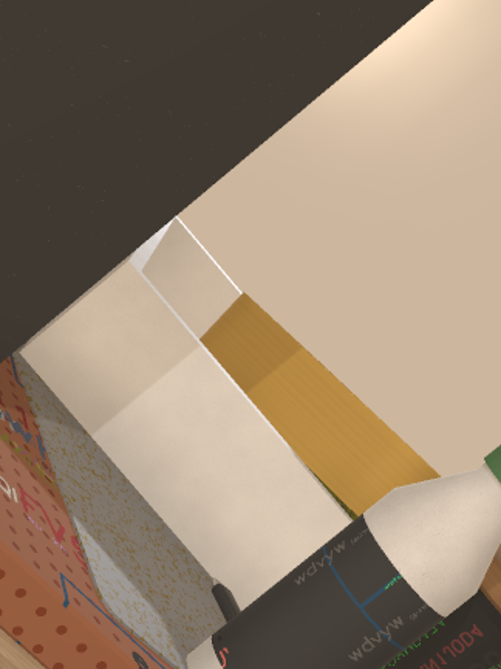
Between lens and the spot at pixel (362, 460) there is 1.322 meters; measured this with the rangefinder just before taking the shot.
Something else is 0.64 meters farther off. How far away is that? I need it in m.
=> It works out to 1.962 meters.
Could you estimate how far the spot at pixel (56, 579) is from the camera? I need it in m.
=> The spot at pixel (56, 579) is at a depth of 1.044 meters.
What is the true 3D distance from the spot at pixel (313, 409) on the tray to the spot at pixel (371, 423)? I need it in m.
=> A string stretched from the spot at pixel (313, 409) on the tray to the spot at pixel (371, 423) would measure 0.042 meters.
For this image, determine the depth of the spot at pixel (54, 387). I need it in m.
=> Along the camera's viewing axis, the spot at pixel (54, 387) is 1.279 meters out.
